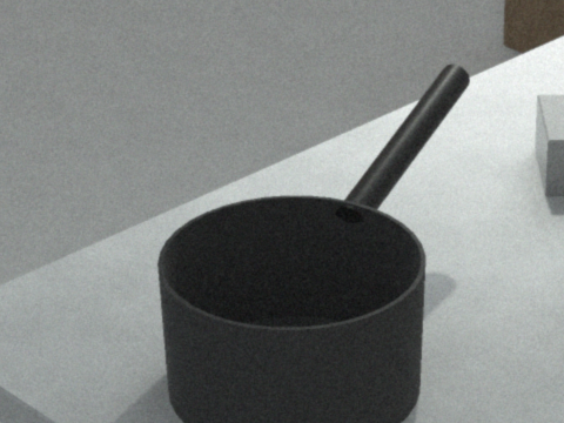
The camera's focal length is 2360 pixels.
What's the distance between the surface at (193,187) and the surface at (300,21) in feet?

1.8 ft

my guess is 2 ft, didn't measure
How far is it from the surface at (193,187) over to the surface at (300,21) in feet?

1.8 ft

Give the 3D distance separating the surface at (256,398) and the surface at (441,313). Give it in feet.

0.7 ft

